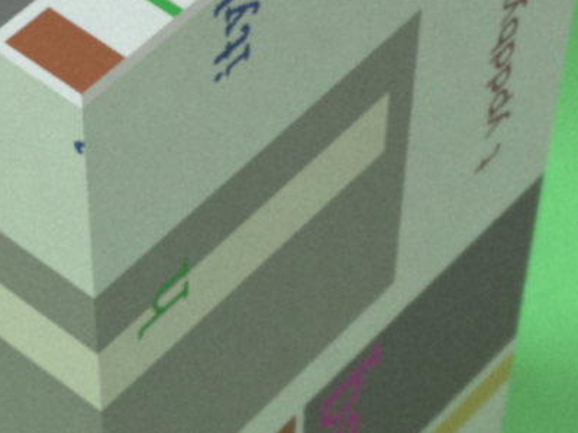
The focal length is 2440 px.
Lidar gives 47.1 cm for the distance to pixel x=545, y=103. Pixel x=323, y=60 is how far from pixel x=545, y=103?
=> 10 cm
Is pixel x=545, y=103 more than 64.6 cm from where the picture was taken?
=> no
